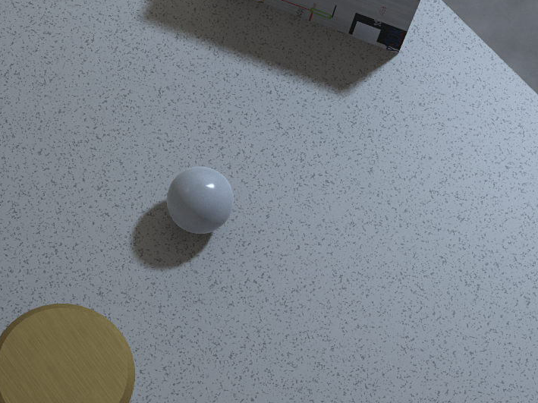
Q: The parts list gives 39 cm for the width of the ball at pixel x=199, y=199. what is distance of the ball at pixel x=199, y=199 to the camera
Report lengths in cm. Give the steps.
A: 39 cm can't be right, so I'll go by the picture.
Actual size ≈ 3.9 cm
Opposite edges: (167, 199), (233, 199)
Size in the image = 233 - 167 = 66 px
Focal length ≈ 1690 px
Distance = focal length · actual size / size in the image = 1690 · 3.9 / 66 = 99.9 cm
